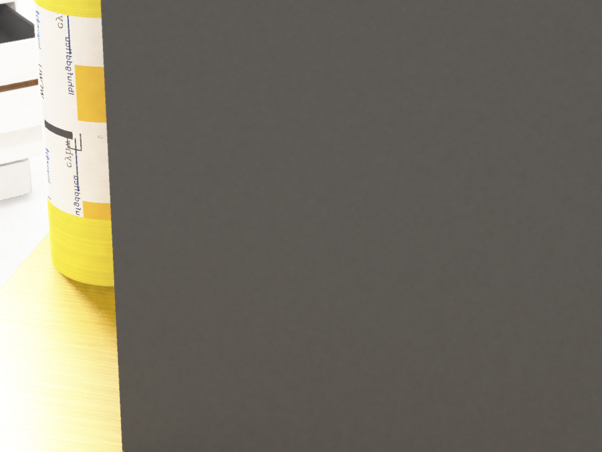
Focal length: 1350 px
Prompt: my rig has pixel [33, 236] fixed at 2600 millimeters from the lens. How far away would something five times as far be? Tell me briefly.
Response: That would be 13000 millimeters.

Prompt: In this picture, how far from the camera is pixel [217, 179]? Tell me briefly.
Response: Seen from the camera, pixel [217, 179] lies at a depth of 511 millimeters.

